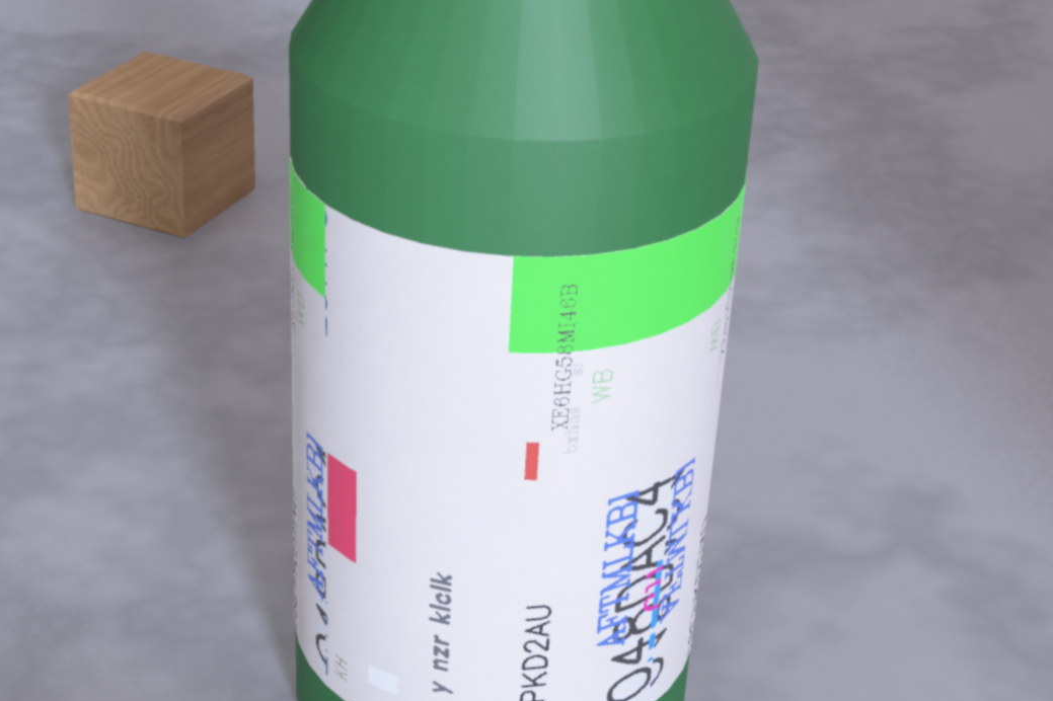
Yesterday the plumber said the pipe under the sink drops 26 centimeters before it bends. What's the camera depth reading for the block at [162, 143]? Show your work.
Actual size ≈ 4.4 cm
Endpoints: (72, 146), (253, 142)
Size in the image = √((253 − 72)² + (146 − 142)²) = 181 px
Focal length ≈ 1950 px
Distance from the camera = focal length × actual size ÷ size in the image = 1950 × 4.4 ÷ 181 = 47.4 cm
